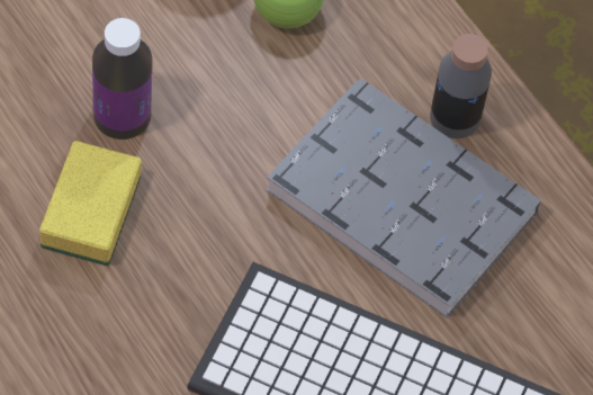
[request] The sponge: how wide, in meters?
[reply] Somewhere near 0.07 meters.
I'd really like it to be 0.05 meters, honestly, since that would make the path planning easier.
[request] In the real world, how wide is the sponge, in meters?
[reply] Looks like 0.07 meters.
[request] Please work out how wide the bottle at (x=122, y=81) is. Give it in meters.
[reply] About 0.05 meters across.
